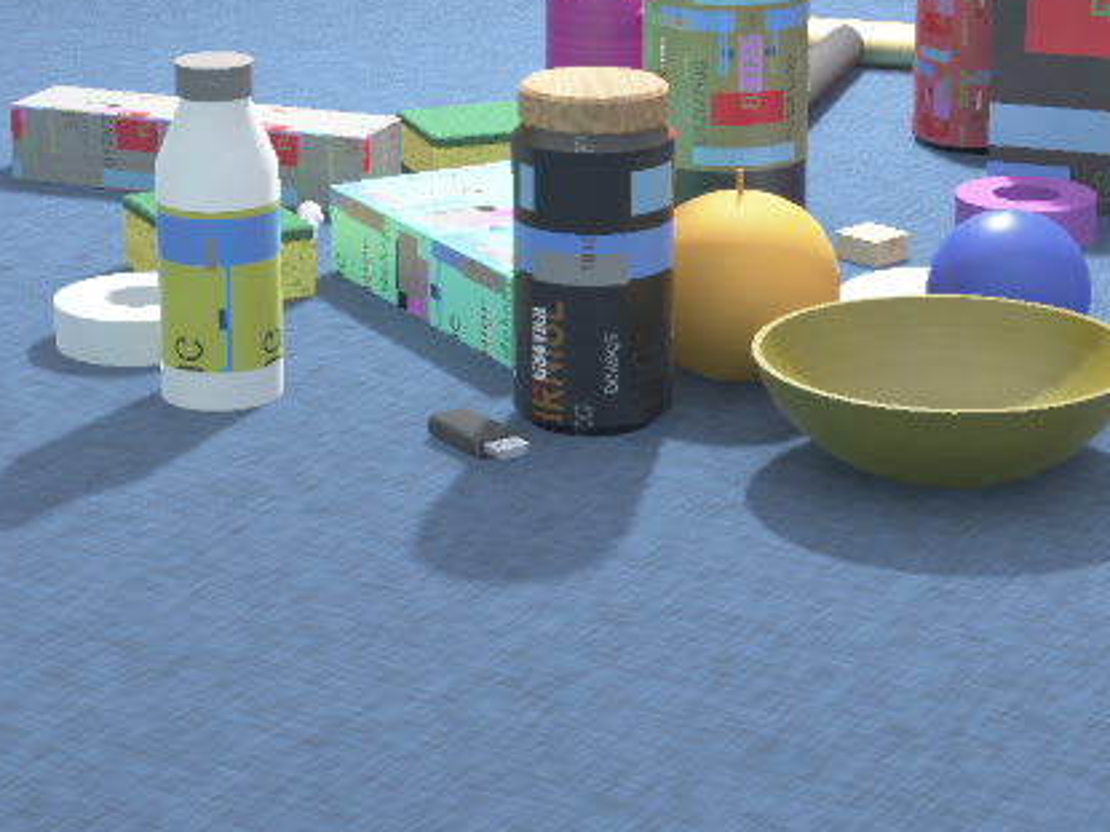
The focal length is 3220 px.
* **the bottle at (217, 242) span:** 5 inches
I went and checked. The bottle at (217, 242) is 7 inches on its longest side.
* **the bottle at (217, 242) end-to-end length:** 7 inches
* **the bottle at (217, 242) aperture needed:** 2 inches
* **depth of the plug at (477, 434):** 61 inches
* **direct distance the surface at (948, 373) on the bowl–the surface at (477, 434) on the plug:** 10 inches
